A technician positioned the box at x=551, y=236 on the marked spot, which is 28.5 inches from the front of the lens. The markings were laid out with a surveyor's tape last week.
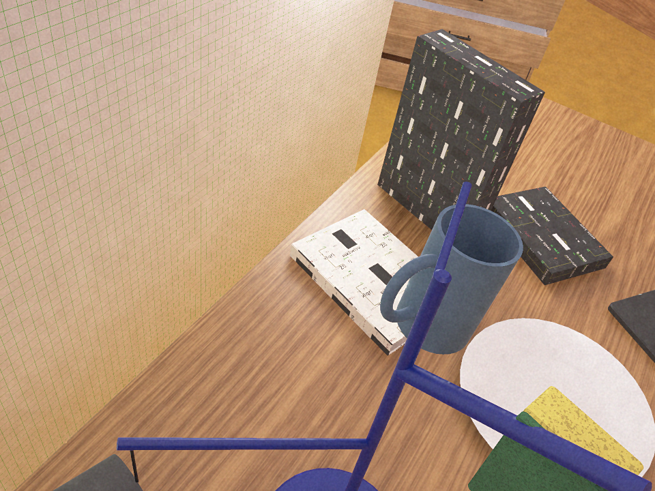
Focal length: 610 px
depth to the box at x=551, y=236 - 28.5 inches.
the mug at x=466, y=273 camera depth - 12.6 inches.
